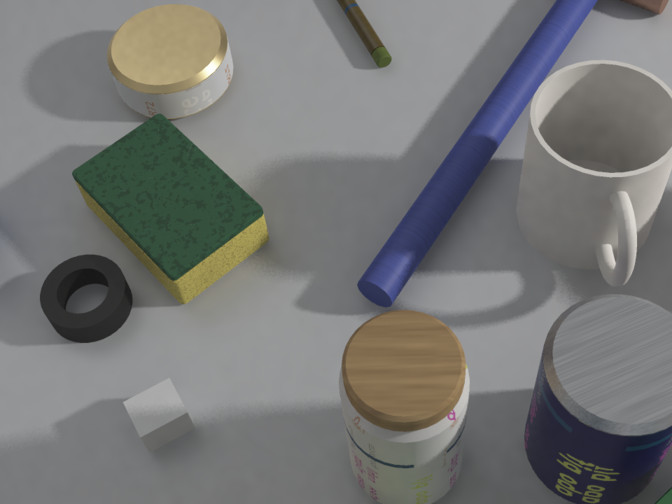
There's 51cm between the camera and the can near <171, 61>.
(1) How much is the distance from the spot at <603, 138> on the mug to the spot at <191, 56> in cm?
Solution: 20.8
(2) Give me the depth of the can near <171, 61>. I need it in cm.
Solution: 51
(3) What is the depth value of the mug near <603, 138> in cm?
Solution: 47.1
